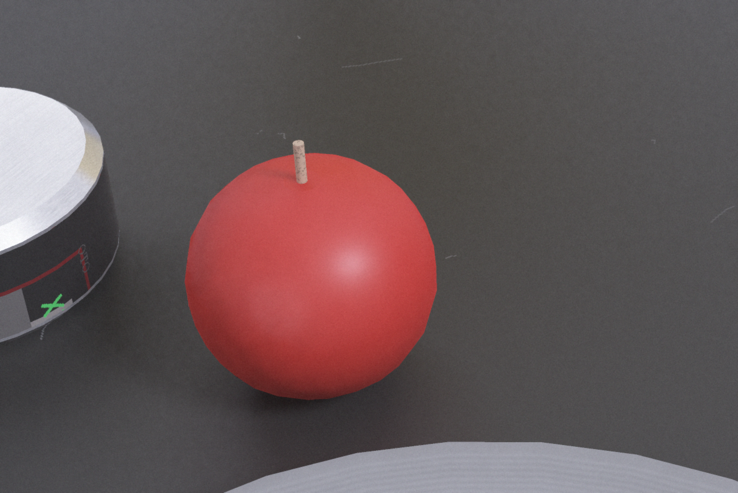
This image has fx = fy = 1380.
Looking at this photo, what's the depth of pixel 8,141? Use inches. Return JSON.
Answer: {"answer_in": 15}
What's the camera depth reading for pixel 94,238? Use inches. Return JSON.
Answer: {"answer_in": 14}
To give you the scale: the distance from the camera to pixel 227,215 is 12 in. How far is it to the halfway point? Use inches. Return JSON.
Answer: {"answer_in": 6}
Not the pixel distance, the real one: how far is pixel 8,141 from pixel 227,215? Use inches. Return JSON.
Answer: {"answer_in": 3}
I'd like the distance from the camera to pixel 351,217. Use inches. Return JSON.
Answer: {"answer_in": 12}
